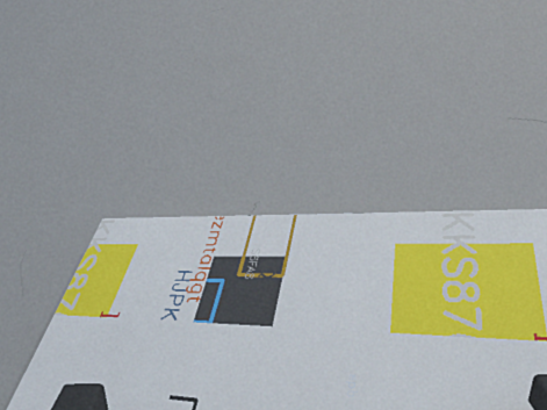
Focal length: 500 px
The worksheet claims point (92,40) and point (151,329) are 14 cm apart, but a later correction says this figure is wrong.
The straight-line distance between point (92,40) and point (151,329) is 27 cm.
